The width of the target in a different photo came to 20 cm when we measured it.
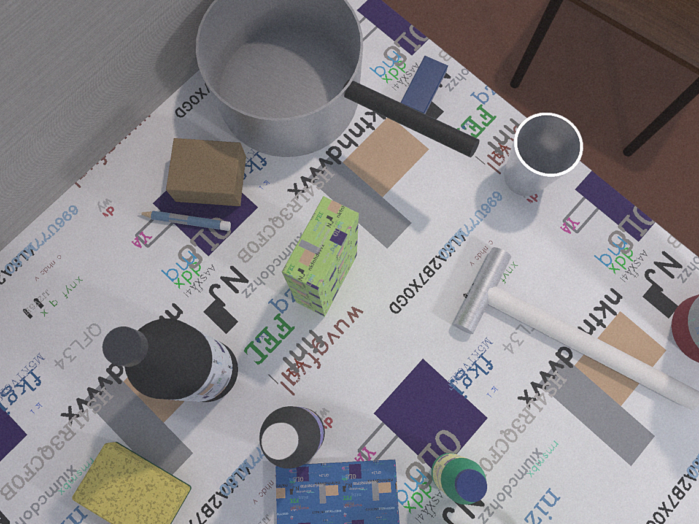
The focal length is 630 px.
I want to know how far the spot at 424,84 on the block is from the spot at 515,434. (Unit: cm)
46.6 cm
